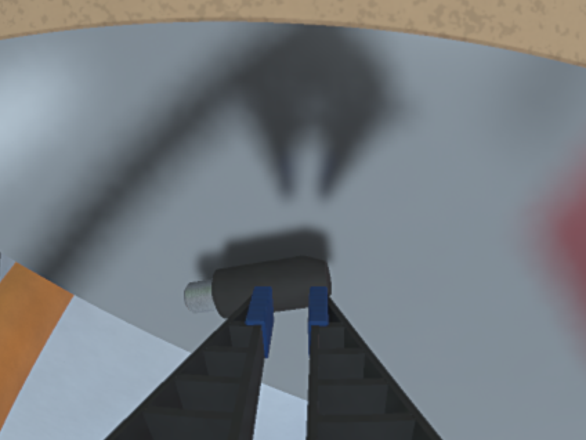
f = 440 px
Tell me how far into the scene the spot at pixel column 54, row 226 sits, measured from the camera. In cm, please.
16.1 centimetres
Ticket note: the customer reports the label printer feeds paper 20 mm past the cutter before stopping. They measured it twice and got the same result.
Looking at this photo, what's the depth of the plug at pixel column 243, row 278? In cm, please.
14.9 centimetres
